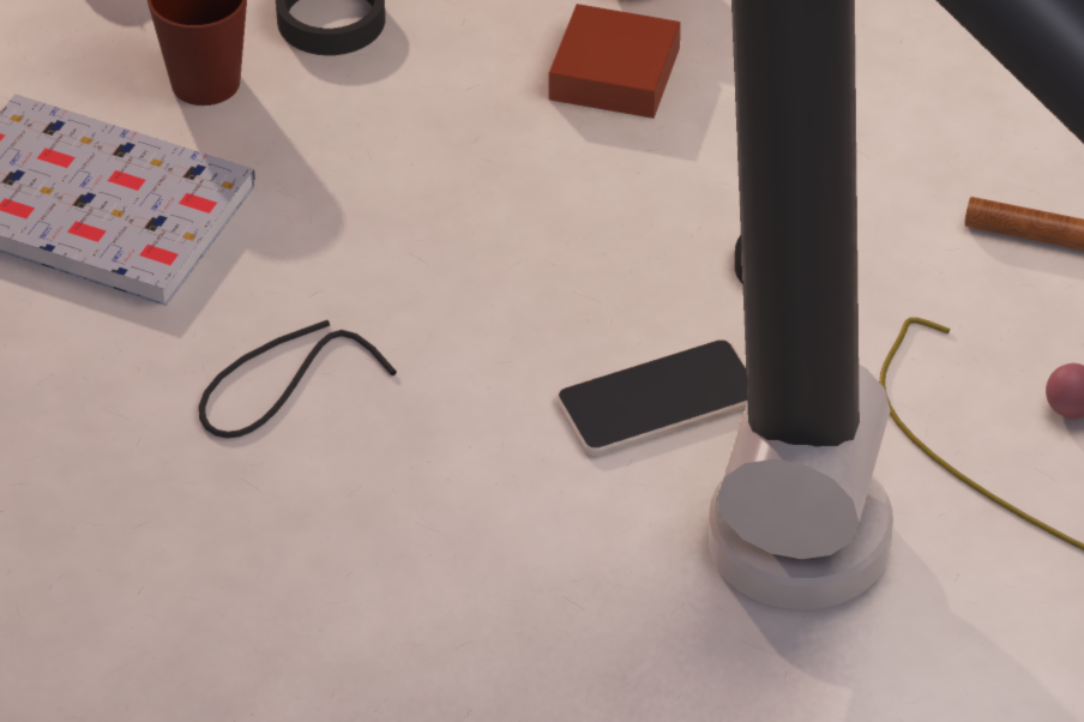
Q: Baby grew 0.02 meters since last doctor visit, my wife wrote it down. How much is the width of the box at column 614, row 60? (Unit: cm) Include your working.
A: Distance from the camera ~ 320.6 cm
Endpoints: (558, 50), (670, 70)
Span in pixels = sqrt((670 - 558)**2 + (70 - 50)**2) = 114 px
Focal length ~ 3850 px
Physical span = distance from the camera * span in pixels / focal length = 320.6 * 114 / 3850 = 9.5 cm
